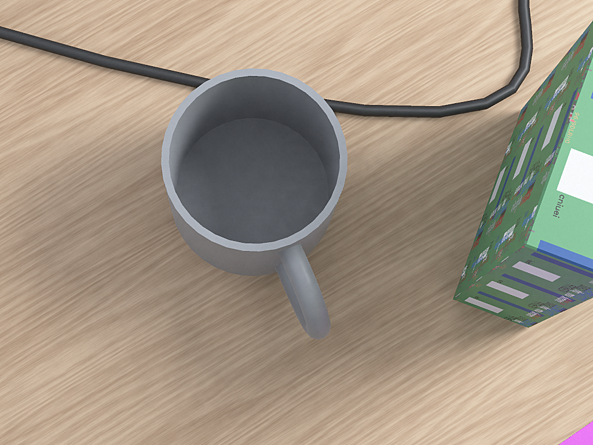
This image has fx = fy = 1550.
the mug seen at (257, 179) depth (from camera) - 68.2 centimetres
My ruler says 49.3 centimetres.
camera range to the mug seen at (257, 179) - 49.3 centimetres
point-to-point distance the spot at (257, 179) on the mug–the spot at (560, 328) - 10.7 centimetres
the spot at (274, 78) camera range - 44.2 centimetres
